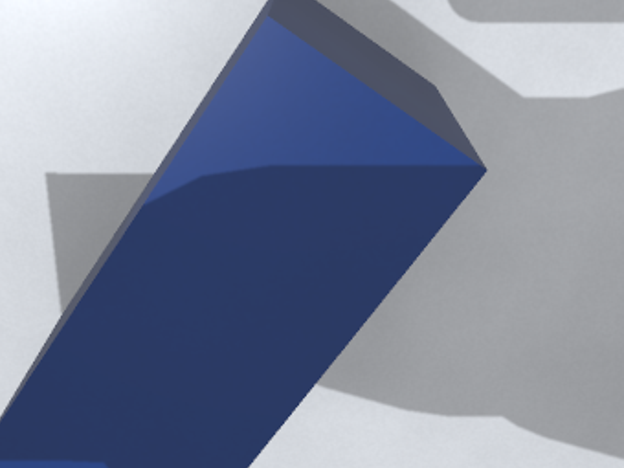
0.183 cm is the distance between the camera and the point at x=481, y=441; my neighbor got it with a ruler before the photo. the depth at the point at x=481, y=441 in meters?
That 0.183 cm doesn't fit this picture. I'd estimate 0.183 meters.
